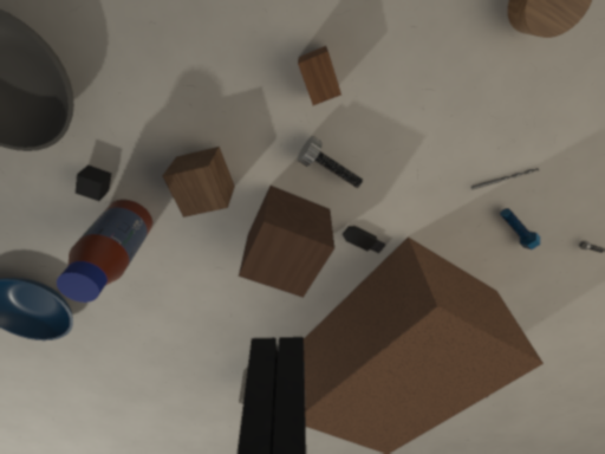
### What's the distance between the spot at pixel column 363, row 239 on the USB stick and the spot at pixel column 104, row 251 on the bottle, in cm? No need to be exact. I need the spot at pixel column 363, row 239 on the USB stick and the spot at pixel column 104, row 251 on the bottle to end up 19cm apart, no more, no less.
22cm.

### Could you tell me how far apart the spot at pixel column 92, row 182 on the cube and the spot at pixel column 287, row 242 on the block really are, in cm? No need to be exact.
17cm.

